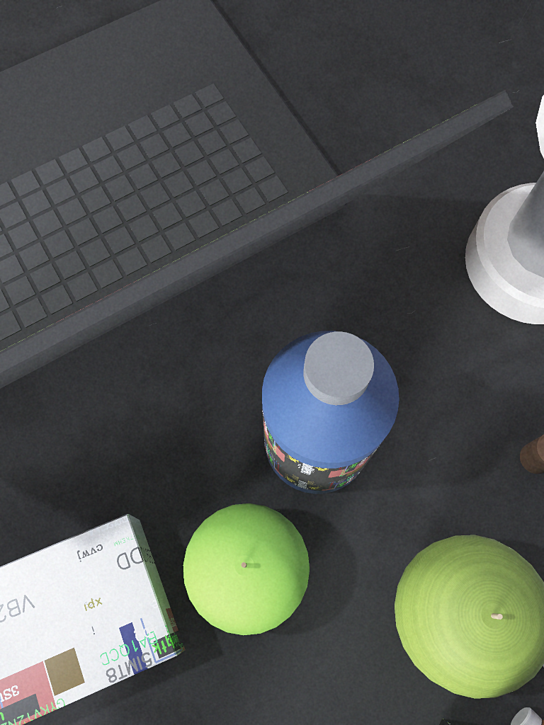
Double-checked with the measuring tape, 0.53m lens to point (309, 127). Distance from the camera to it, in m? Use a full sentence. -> Point (309, 127) is at a depth of 0.53m.
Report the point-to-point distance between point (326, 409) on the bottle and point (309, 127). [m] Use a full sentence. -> Measured point to point, point (326, 409) on the bottle and point (309, 127) are 0.298m apart.
